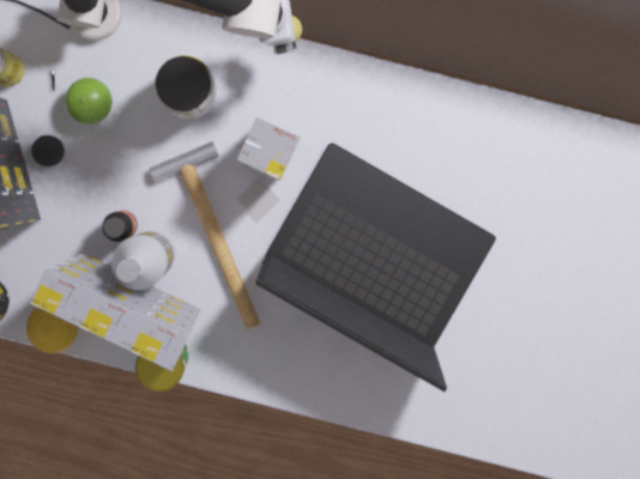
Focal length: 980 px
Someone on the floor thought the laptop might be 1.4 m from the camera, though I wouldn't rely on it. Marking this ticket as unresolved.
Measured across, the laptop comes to 0.3 m.
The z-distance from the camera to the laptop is 1.6 m.
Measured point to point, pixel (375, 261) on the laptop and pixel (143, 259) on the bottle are 0.4 m apart.
